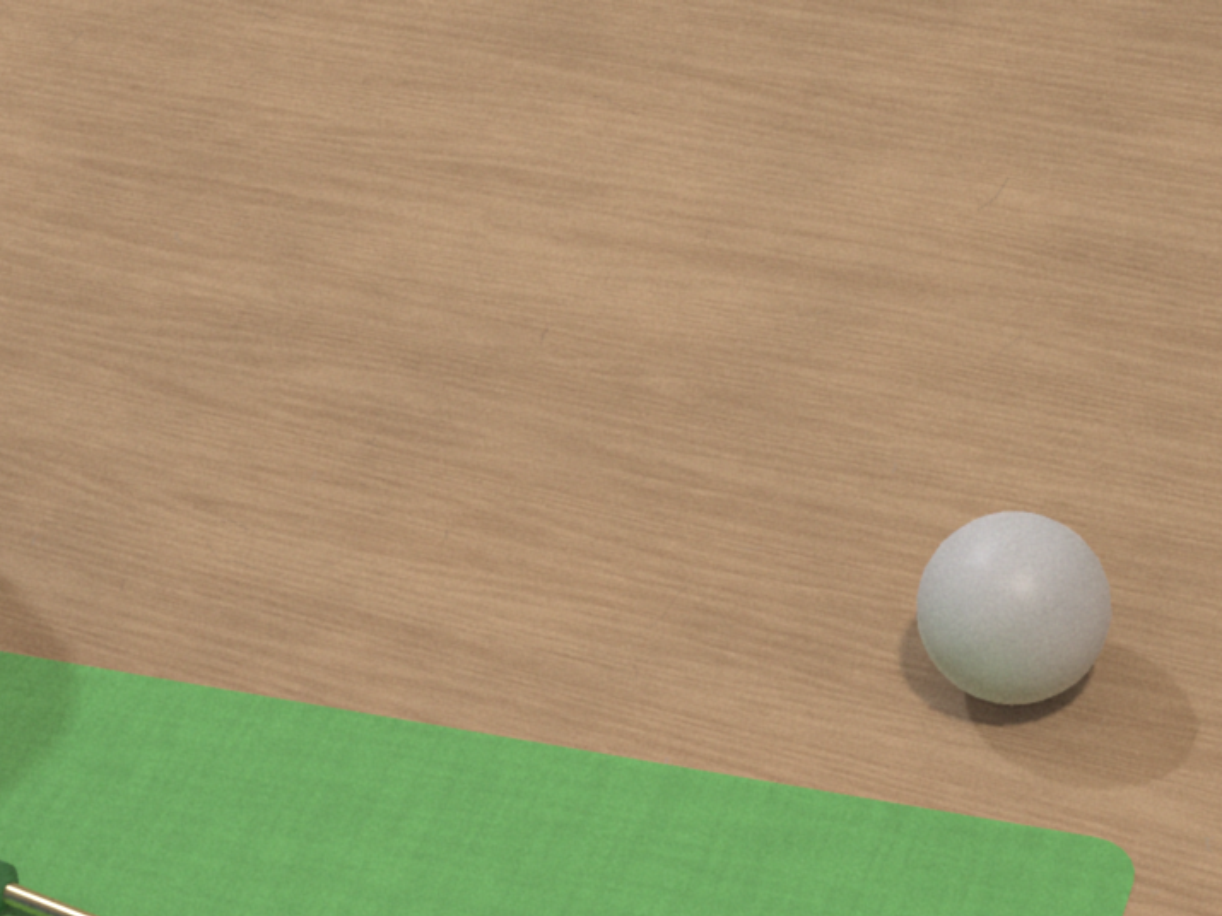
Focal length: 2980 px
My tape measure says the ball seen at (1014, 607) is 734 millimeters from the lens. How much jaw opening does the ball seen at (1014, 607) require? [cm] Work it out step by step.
Depth = 73.4 cm, as given
Edge pixels: (916, 607), (1110, 607)
Apparent span = 1110 - 916 = 194 px
Real span = depth * apparent span / focal length = 73.4 * 194 / 2980 = 4.8 cm
